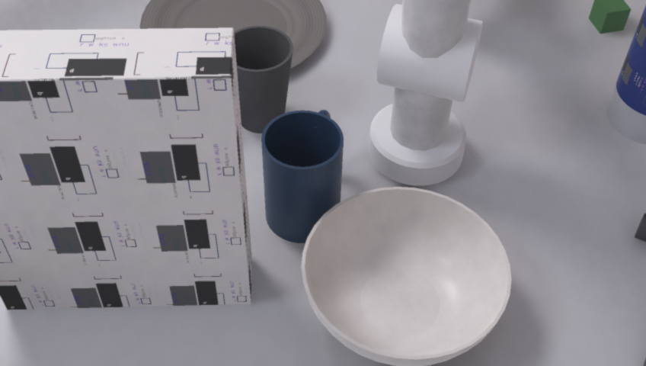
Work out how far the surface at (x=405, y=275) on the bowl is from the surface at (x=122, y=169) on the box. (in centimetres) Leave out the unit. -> 30.2
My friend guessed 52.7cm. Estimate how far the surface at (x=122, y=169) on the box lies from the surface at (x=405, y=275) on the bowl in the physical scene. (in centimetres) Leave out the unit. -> 30.2
